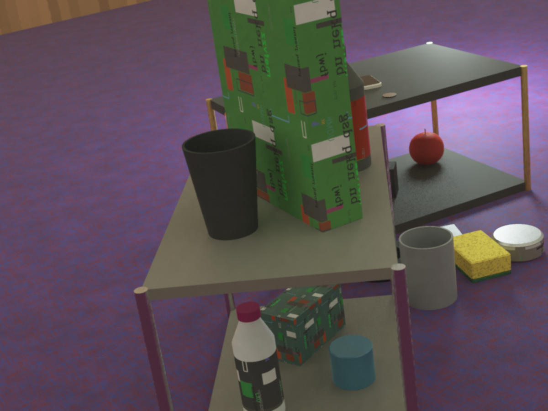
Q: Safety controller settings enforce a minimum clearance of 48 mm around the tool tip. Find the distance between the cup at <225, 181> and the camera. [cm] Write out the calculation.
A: True span ≈ 12.8 cm
Edge pixels: (218, 129), (221, 239)
Span in pixels = √((221 - 218)² + (239 - 129)²) = 110 px
Focal length ≈ 920 px
Distance from the camera = focal length × true span / span in pixels = 920 × 12.8 / 110 = 107.1 cm
